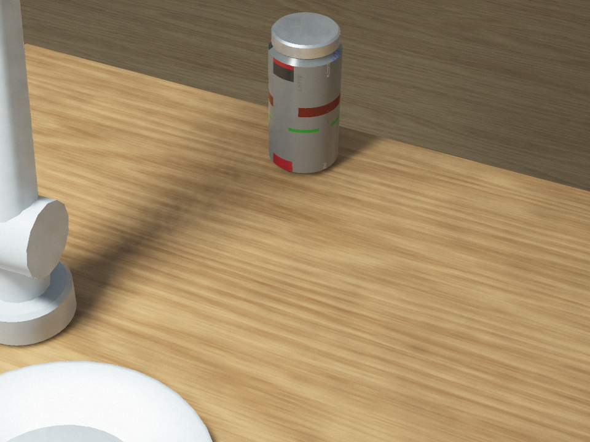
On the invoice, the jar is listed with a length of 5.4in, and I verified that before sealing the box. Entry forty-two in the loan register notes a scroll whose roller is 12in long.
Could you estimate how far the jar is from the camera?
35in.
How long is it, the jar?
It's 5.4in long.
